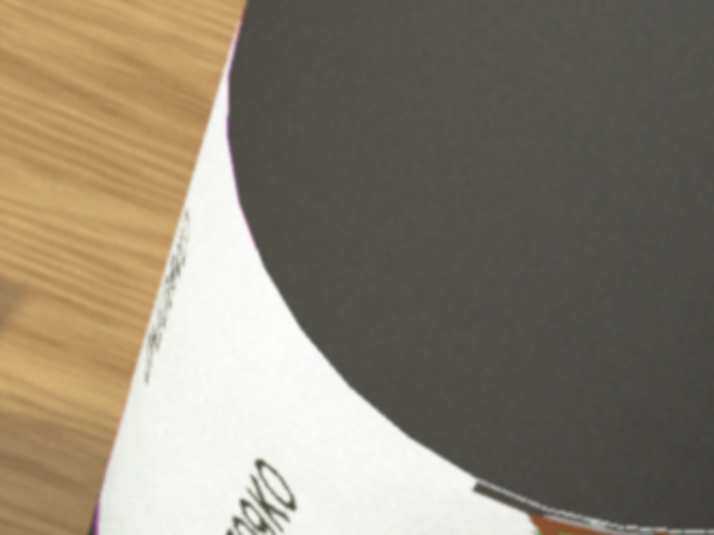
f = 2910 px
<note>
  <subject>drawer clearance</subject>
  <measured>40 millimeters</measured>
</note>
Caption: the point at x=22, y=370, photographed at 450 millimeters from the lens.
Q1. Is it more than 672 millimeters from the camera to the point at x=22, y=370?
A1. no

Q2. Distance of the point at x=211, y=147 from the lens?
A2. about 307 millimeters

